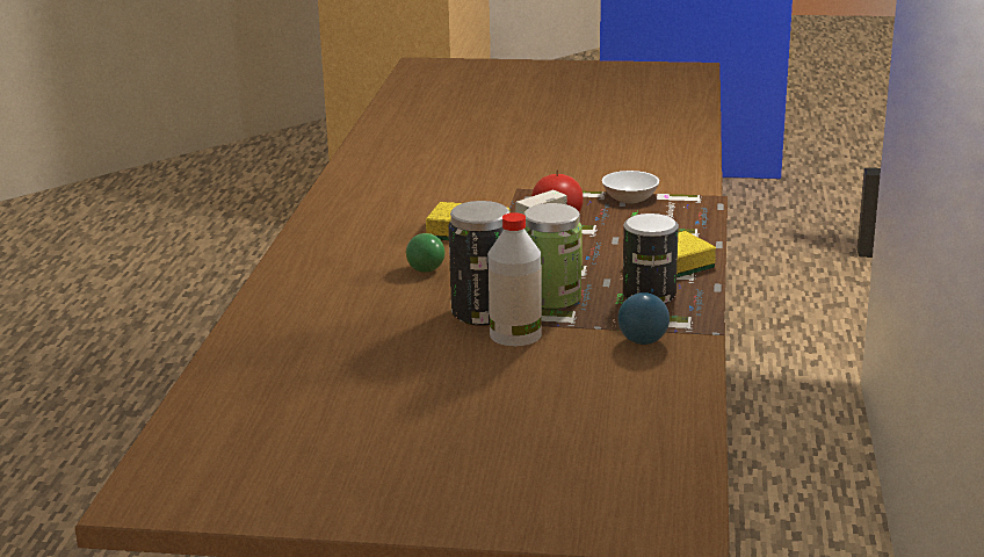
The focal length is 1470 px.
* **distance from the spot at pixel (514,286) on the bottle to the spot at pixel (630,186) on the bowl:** 0.59 m
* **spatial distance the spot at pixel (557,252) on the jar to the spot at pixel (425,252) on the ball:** 0.23 m
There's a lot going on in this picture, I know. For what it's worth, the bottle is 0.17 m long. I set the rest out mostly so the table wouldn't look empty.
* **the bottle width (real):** 0.06 m
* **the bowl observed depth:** 2.35 m
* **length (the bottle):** 0.17 m
